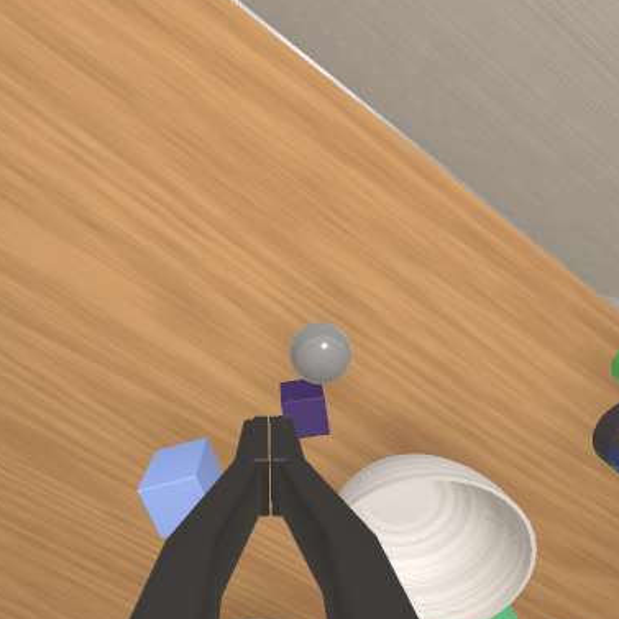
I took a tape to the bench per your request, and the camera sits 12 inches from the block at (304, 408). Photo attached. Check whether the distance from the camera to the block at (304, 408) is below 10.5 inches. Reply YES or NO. NO.
